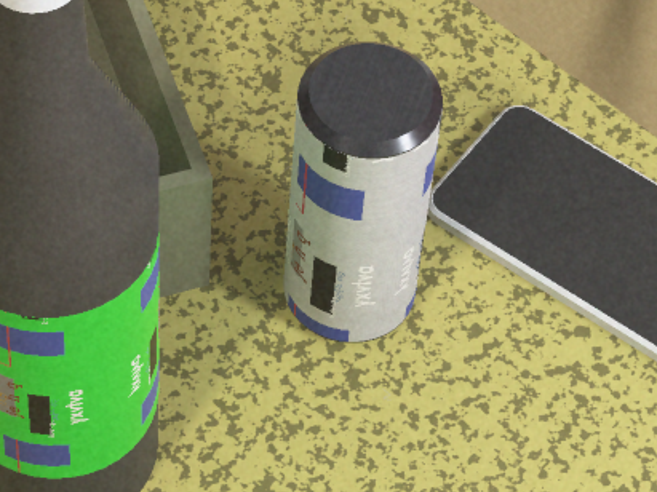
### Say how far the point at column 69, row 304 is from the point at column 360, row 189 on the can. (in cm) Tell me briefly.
Roughly 13.9 centimetres.

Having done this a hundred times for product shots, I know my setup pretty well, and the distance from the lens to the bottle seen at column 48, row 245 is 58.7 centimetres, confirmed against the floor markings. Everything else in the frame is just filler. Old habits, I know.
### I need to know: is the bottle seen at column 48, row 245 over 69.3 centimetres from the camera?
No.

